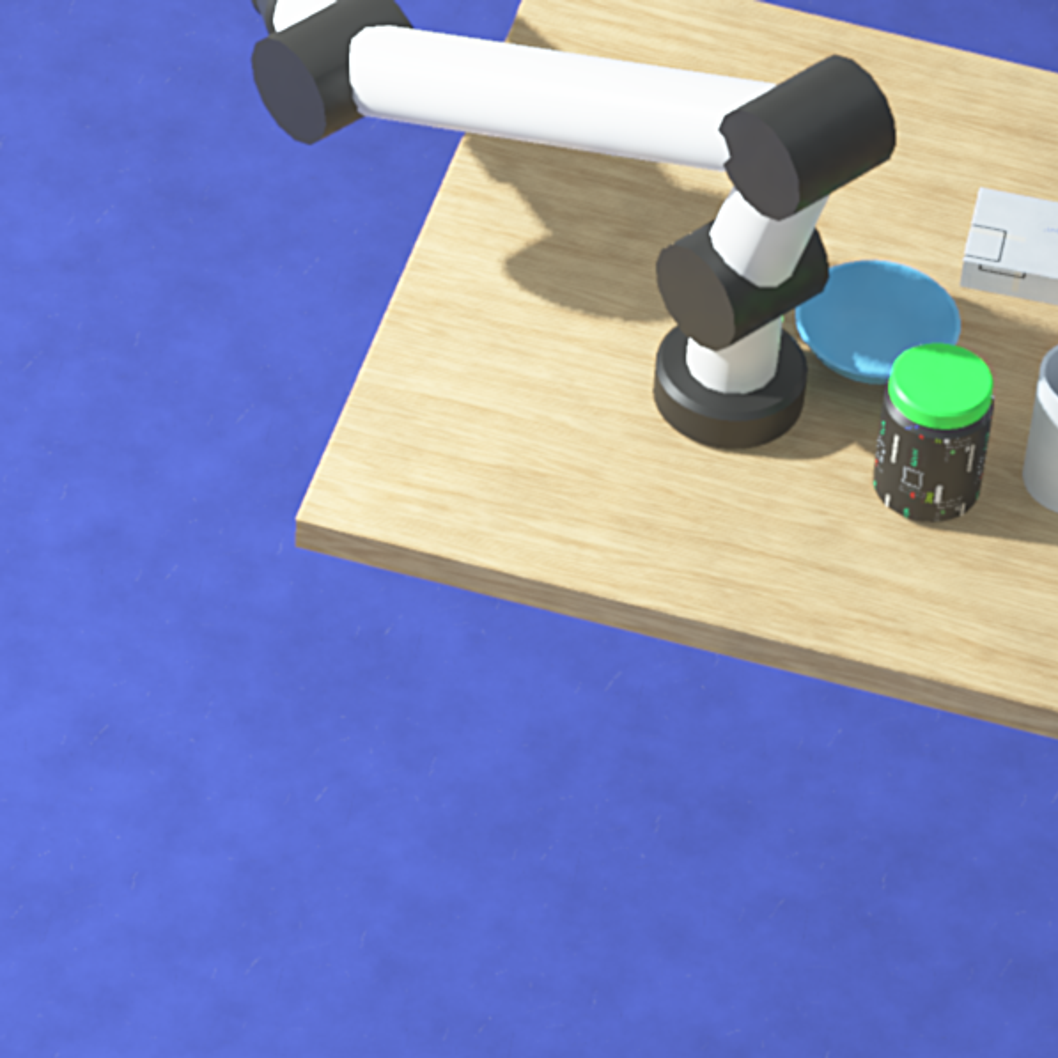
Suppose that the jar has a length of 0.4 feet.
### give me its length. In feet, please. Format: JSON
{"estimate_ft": 0.4}

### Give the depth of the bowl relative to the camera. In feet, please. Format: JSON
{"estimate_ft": 13.7}

